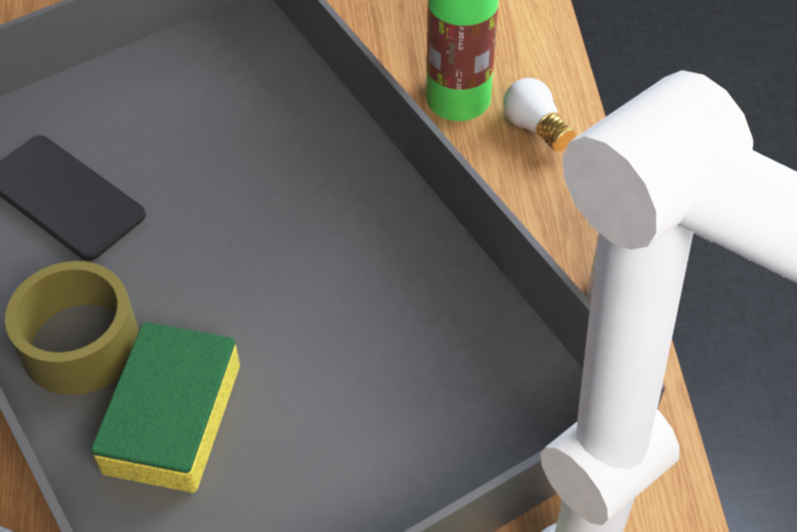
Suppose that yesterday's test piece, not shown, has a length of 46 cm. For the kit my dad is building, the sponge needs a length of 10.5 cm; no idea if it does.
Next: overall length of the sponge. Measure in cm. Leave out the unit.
11.9
